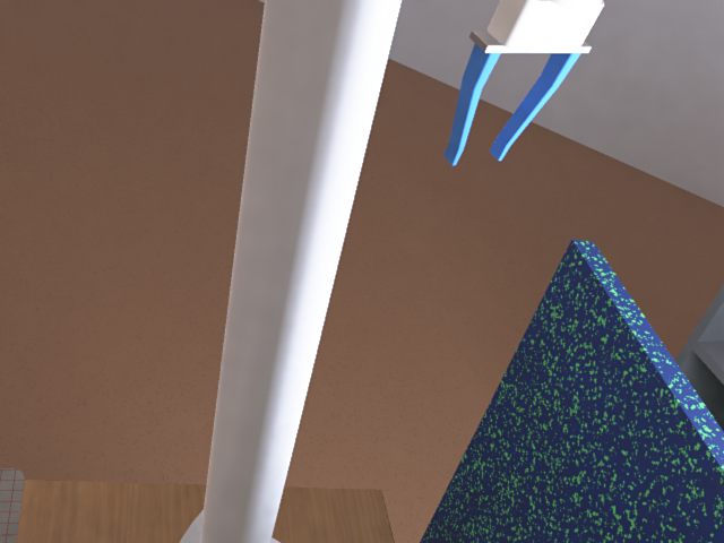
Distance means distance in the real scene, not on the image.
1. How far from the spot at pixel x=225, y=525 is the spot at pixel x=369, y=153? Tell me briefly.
Looks like 92.7 inches.
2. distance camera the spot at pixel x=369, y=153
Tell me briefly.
109.4 inches or so.
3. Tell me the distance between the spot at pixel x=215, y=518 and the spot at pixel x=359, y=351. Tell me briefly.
Roughly 56.9 inches.
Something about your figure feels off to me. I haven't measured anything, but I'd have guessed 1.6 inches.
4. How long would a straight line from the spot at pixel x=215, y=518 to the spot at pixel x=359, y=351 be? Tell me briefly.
Roughly 56.9 inches.
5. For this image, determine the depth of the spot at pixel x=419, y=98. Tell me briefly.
About 129.3 inches from the camera.
